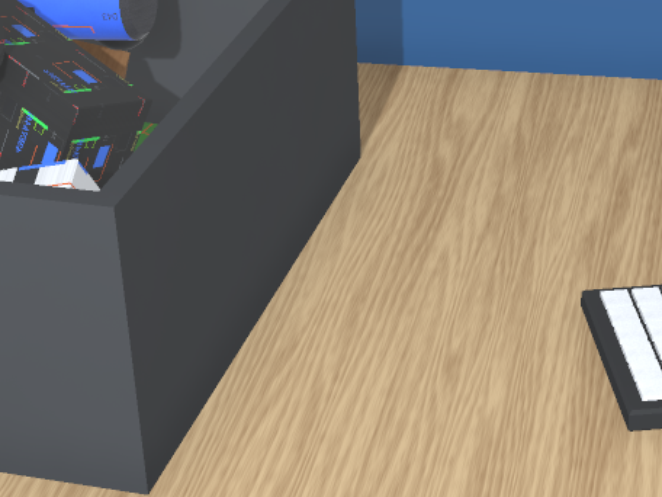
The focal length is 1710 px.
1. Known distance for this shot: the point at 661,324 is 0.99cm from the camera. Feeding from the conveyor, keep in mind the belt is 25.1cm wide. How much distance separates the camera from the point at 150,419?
88.6cm
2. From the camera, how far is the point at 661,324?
Roughly 98.4cm. The 0.99cm figure must have the wrong number or unit.
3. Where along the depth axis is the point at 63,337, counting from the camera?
86cm
